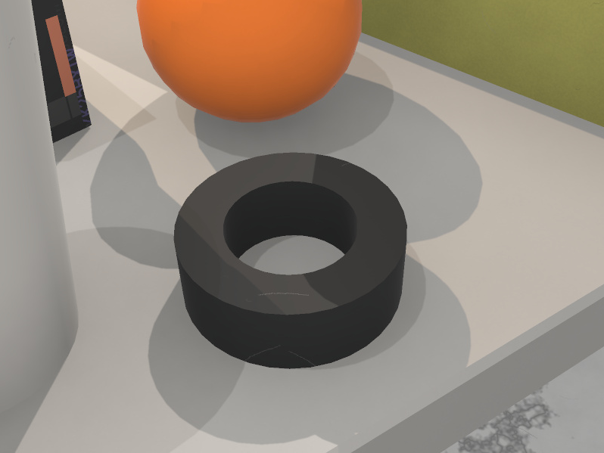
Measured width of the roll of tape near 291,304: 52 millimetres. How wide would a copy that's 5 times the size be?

260 millimetres

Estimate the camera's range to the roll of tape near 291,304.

Approx. 178 millimetres

